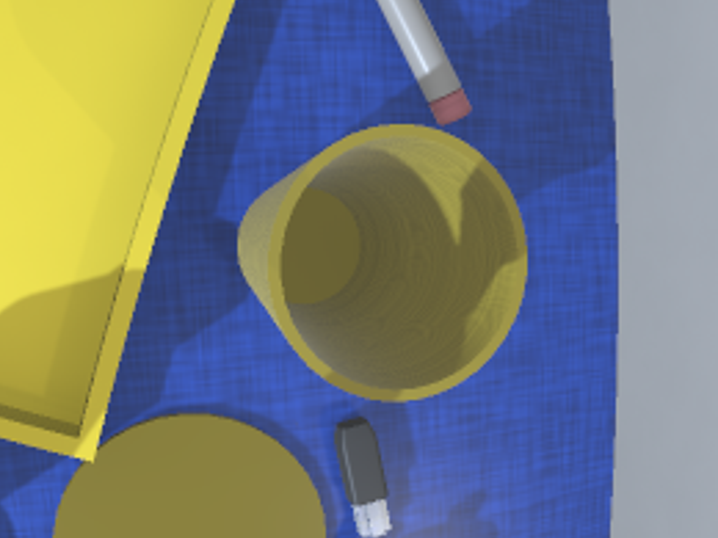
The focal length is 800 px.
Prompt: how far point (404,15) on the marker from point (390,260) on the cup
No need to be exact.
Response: Roughly 9 centimetres.

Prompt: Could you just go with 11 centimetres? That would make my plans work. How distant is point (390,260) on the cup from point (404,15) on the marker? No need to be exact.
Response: roughly 9 centimetres

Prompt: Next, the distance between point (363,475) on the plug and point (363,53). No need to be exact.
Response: Estimated: 16 centimetres.

